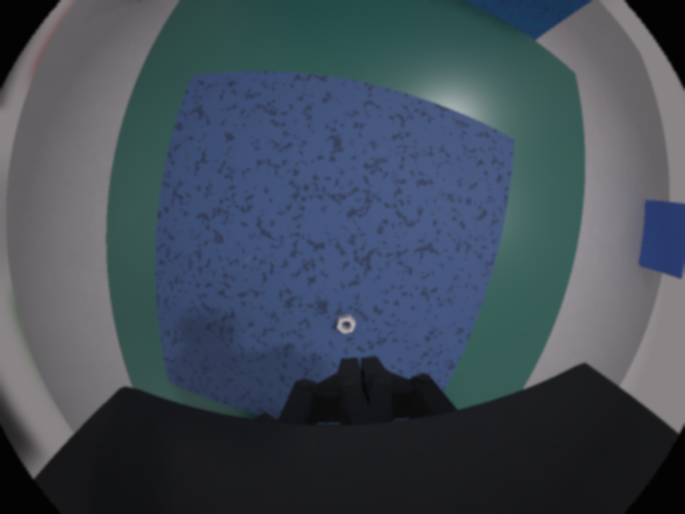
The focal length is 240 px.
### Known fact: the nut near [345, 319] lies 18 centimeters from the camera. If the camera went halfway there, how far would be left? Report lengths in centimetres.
9 centimeters

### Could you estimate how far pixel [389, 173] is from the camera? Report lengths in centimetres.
~16.7 centimeters

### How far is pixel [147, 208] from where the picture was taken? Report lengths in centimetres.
~16.5 centimeters

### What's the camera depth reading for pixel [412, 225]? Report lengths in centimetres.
~17.5 centimeters

